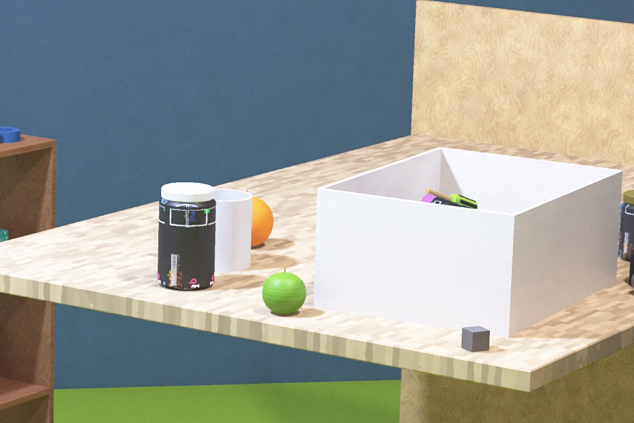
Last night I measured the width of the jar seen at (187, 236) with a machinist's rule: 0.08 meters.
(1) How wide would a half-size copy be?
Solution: That comes to 0.04 meters.
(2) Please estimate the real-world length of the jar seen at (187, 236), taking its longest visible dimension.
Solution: 0.15 meters.
